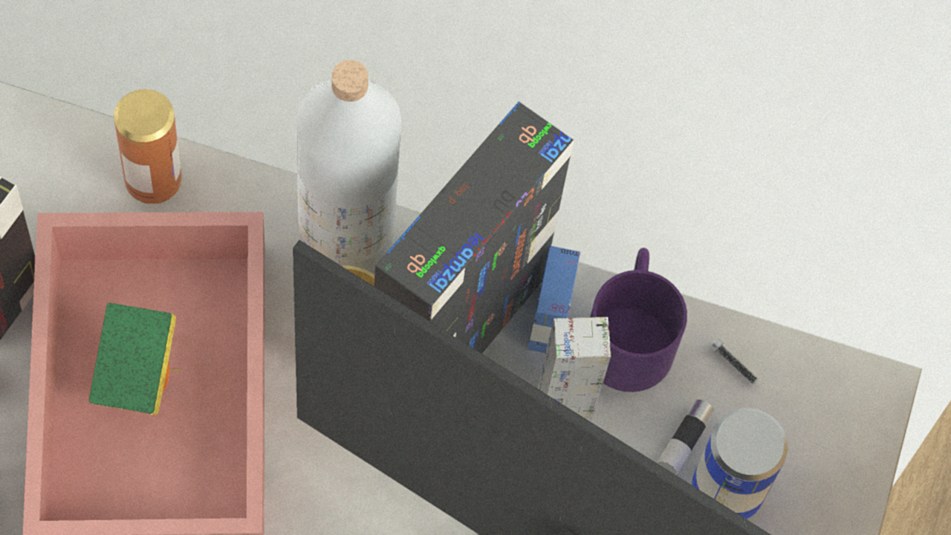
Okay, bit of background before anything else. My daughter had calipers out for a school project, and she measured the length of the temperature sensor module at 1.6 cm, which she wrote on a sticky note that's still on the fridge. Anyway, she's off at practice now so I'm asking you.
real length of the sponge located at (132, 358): 9 cm
